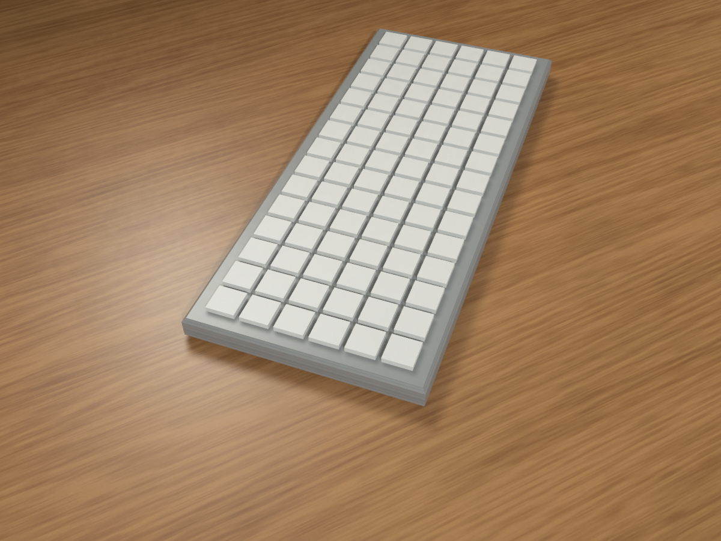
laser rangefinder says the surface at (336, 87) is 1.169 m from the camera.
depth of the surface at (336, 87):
1.169 m.
